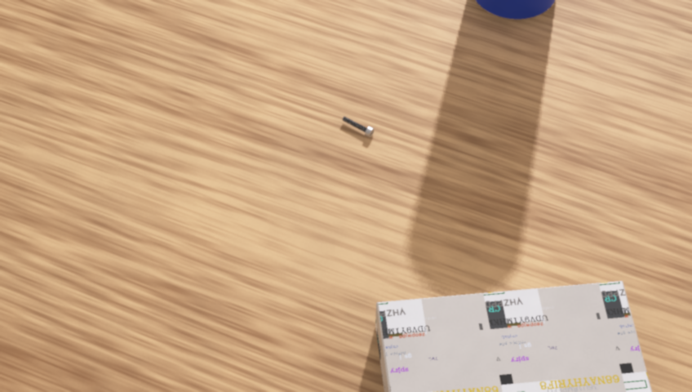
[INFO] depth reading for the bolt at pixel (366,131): 747 mm
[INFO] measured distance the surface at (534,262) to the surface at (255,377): 159 mm
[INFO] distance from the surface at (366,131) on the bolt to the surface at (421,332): 143 mm
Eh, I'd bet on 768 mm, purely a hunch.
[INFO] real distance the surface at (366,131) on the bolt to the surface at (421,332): 143 mm
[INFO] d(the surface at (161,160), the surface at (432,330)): 189 mm
